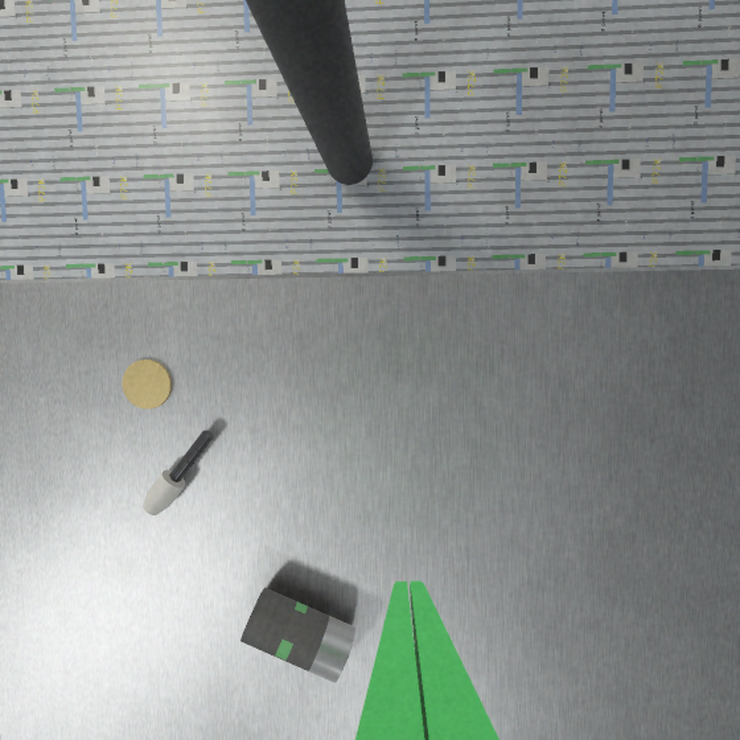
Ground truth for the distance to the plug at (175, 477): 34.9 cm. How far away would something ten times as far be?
349 cm
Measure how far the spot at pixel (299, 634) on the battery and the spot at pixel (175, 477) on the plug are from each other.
13 cm
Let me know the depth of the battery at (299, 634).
33.3 cm
